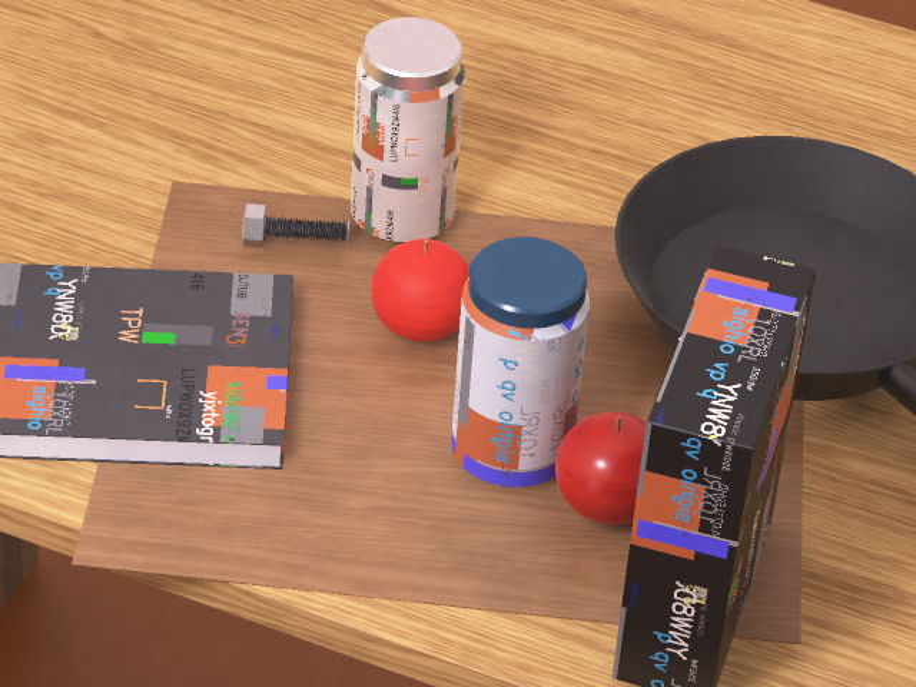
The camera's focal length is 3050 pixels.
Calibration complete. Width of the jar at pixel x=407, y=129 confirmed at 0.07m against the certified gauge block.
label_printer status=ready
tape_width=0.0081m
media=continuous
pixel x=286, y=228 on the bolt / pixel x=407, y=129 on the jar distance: 0.11m
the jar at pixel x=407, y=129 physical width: 0.07m
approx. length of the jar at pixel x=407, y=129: 0.15m
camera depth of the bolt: 2.05m
